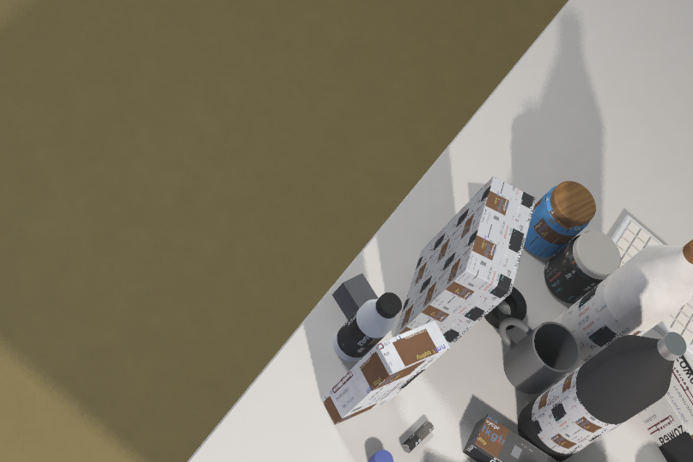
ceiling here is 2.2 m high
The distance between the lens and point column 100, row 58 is 3 m.
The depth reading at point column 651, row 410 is 2 m.
